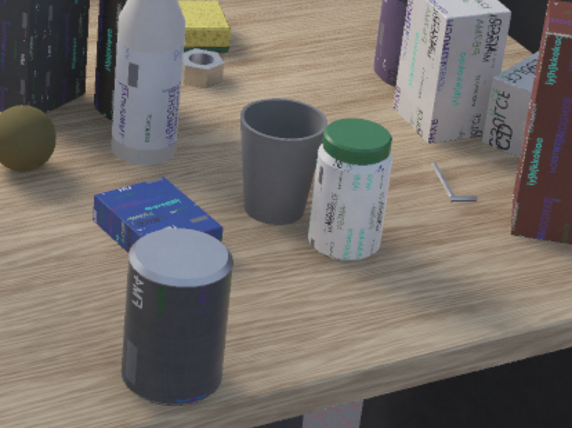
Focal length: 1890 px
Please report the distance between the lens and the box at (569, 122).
1.55 m
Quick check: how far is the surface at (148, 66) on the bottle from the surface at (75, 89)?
0.16 m
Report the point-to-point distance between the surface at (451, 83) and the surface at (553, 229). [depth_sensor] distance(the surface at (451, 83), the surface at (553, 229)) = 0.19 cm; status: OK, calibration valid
About 0.19 m, going by the photo. Is 0.19 cm a typo?
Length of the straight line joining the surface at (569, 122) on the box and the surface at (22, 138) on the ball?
0.46 m
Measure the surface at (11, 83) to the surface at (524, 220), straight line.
0.47 m
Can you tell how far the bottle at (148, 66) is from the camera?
1.61 m
